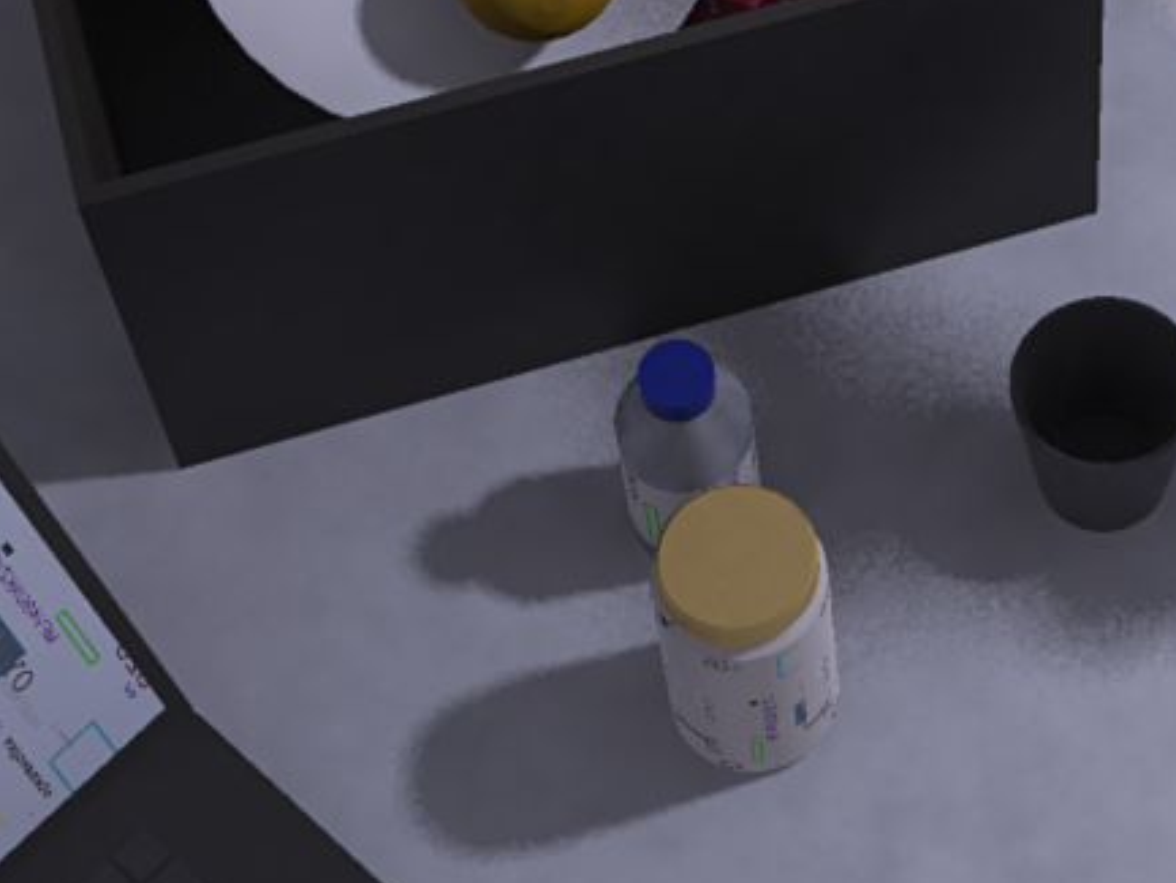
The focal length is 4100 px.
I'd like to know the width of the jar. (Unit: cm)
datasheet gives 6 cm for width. 6
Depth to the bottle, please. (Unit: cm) 150
